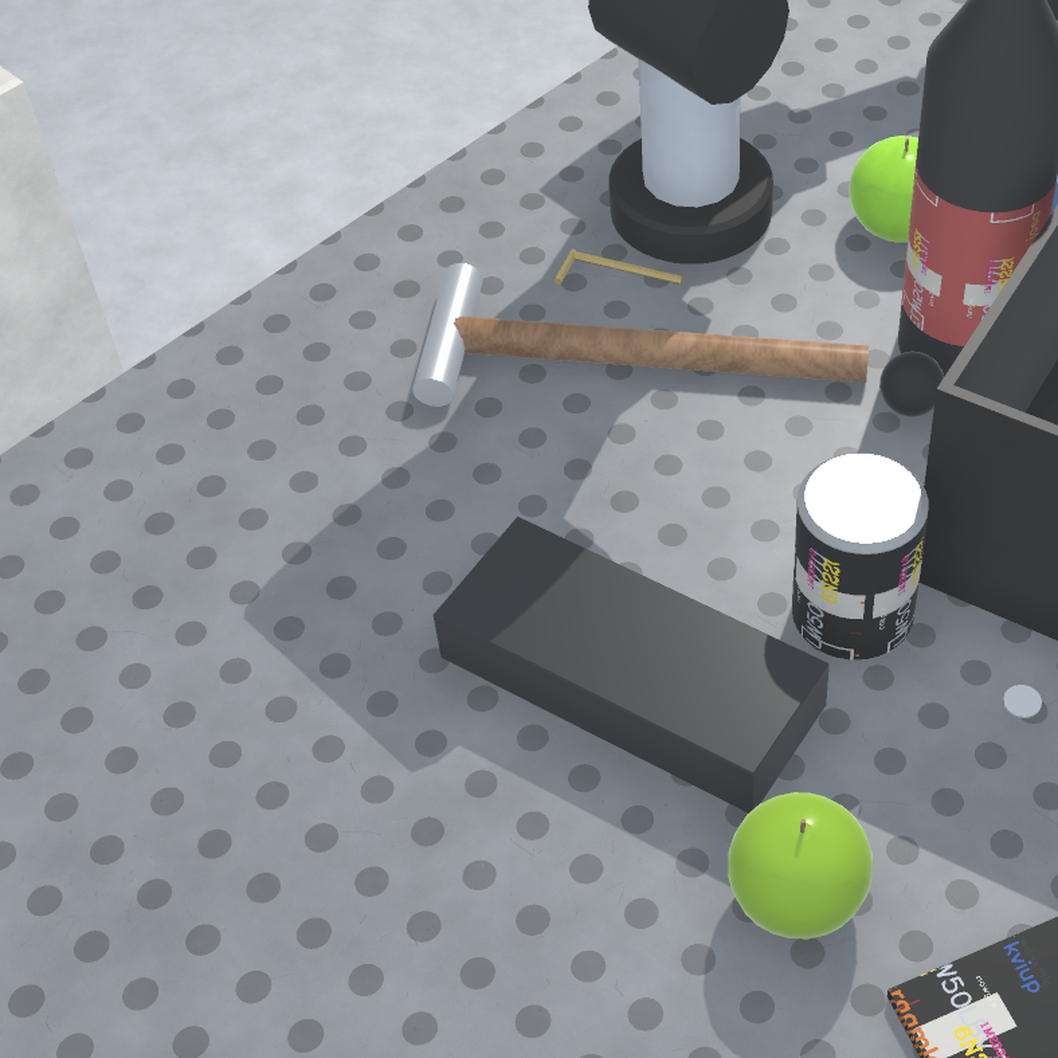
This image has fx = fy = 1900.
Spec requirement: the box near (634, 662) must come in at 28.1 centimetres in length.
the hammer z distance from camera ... 126.5 centimetres.
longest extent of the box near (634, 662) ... 21.8 centimetres.
